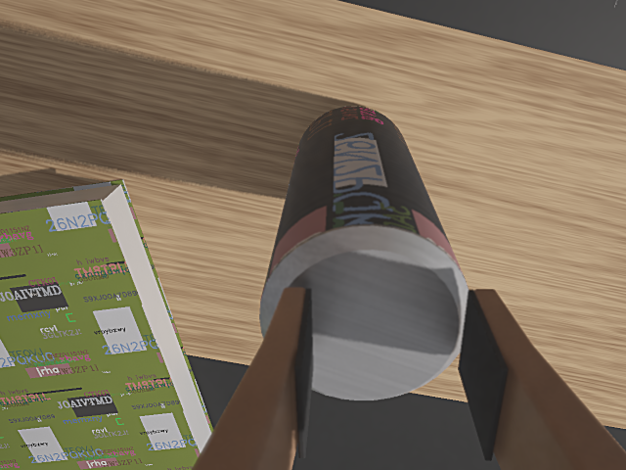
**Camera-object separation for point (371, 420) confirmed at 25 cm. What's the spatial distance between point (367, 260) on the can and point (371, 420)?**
19 cm

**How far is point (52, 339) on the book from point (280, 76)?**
14 cm

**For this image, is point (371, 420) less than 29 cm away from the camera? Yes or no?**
yes

